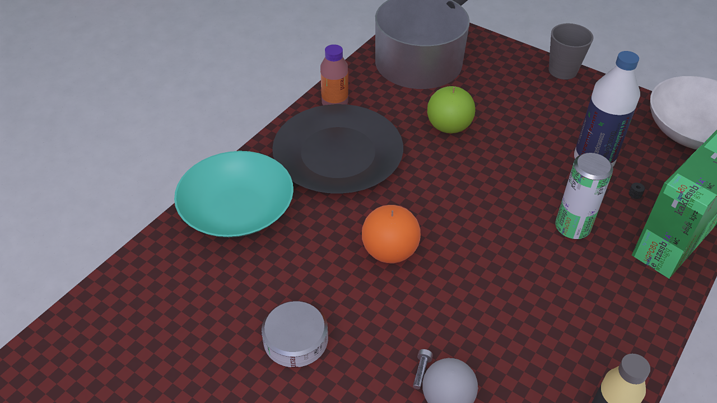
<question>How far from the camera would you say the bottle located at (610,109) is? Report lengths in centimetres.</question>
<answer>109.3</answer>
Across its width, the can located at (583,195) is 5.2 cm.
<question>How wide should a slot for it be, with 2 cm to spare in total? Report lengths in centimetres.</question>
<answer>7.2</answer>
